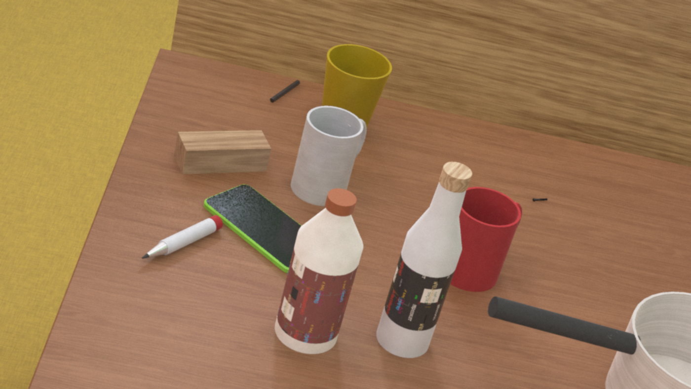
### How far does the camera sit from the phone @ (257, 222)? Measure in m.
1.51

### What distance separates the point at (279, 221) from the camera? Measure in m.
1.53

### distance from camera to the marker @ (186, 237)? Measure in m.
1.45

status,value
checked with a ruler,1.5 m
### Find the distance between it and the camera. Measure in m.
1.5

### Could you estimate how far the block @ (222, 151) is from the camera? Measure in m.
1.63

